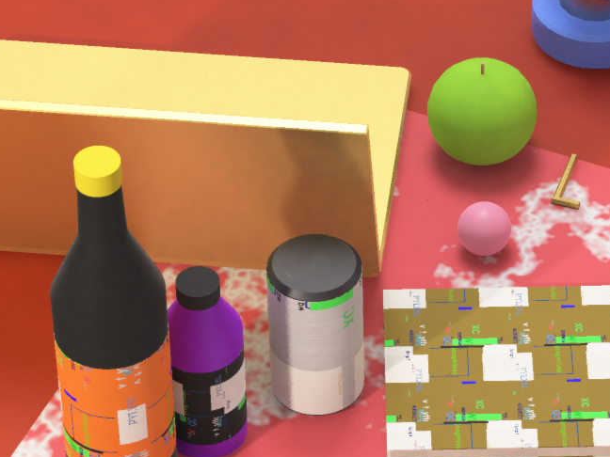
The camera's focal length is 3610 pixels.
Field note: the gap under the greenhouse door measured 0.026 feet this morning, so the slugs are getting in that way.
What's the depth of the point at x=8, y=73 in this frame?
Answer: 9.2 feet
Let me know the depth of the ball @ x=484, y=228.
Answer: 8.6 feet
